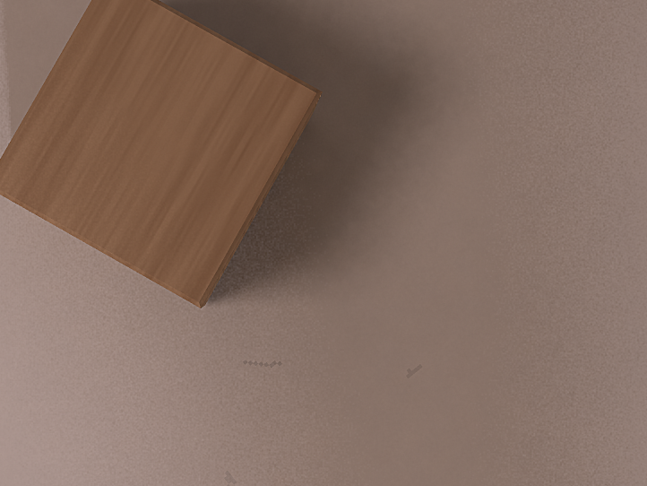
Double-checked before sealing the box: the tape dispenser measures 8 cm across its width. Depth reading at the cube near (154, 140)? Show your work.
True size ≈ 3.7 cm
Opposite edges: (47, 78), (263, 201)
Size in pixels = √((263 - 47)² + (201 - 78)²) = 249 px
Focal length ≈ 1750 px
Depth = focal length × true size / size in pixels = 1750 × 3.7 / 249 = 26.0 cm
